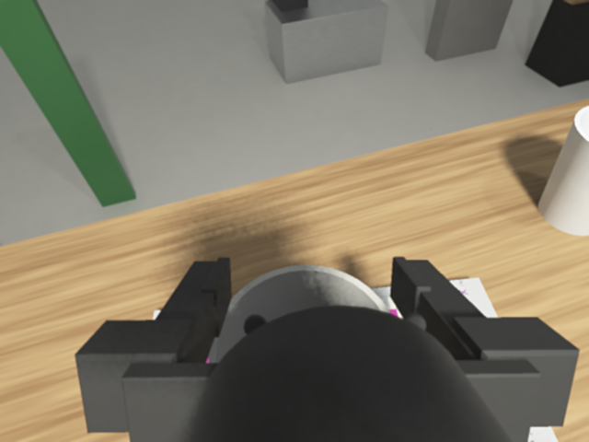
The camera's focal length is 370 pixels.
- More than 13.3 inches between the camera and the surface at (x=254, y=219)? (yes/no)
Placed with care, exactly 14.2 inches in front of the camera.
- yes
